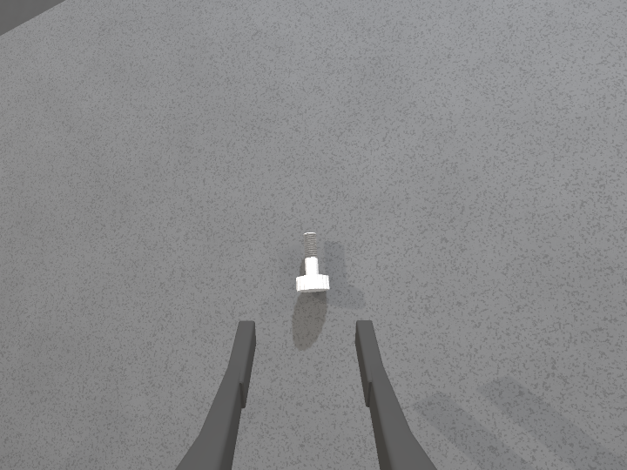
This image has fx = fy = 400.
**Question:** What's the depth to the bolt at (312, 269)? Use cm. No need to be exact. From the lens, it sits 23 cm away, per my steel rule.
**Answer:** 23

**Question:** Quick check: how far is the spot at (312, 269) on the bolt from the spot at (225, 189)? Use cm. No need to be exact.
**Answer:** 9

